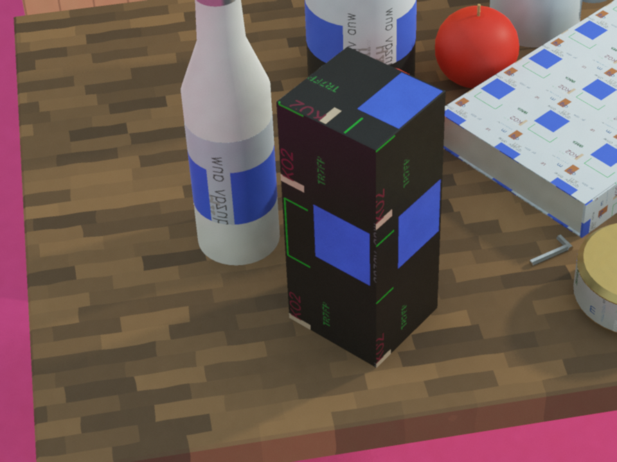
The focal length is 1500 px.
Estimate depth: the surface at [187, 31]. Looks like 128.7 centimetres.
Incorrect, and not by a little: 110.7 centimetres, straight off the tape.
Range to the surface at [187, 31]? From what you told me, 110.7 centimetres.
